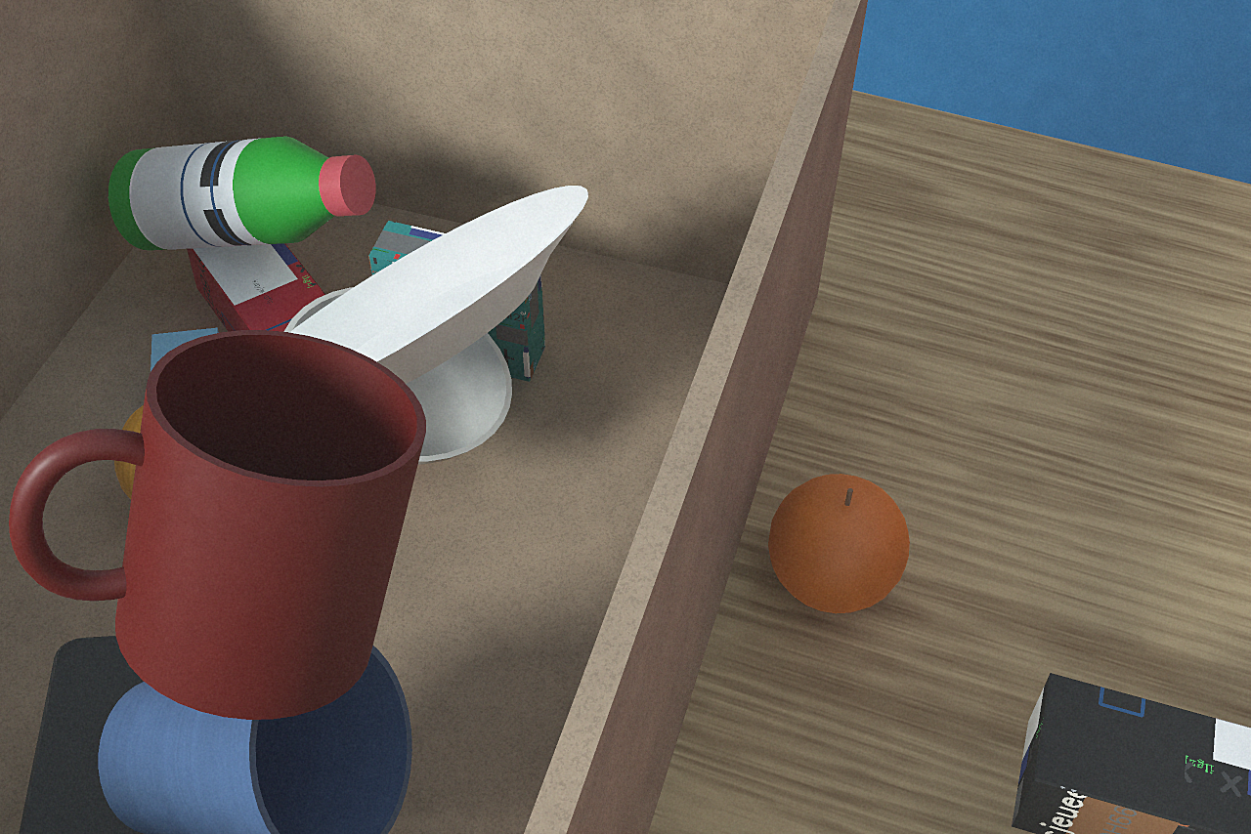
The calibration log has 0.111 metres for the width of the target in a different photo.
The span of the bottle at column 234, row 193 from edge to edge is 0.053 metres.
